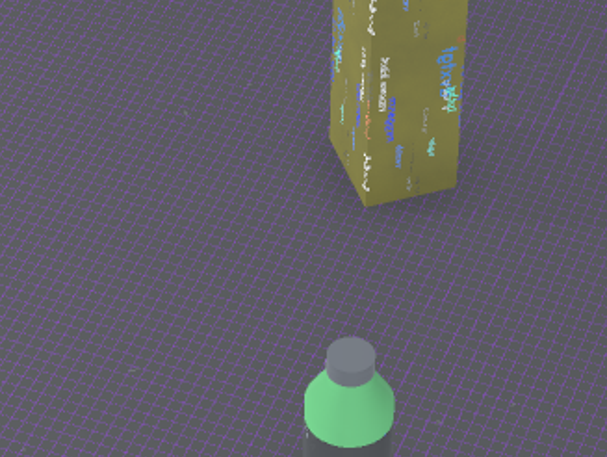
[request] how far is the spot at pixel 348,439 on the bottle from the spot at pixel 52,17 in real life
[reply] 1.8 ft.
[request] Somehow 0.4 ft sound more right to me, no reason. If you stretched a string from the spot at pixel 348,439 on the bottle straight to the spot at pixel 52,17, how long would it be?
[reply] 1.8 ft.
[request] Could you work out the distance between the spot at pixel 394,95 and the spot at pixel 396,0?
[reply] 0.3 ft.
